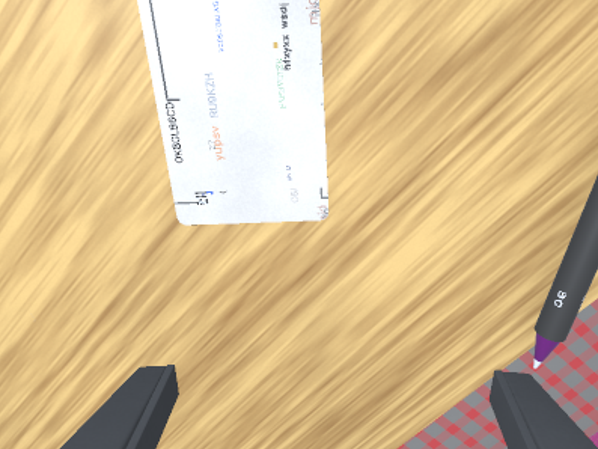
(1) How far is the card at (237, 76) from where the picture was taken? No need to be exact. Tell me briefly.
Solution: 17 cm or so.
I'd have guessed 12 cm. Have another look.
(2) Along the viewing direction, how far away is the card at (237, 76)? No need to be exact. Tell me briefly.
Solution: Somewhere near 17 cm.
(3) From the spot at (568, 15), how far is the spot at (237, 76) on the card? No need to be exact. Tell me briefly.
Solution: Close to 10 cm.
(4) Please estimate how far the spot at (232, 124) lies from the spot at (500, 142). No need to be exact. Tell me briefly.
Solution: Close to 9 cm.
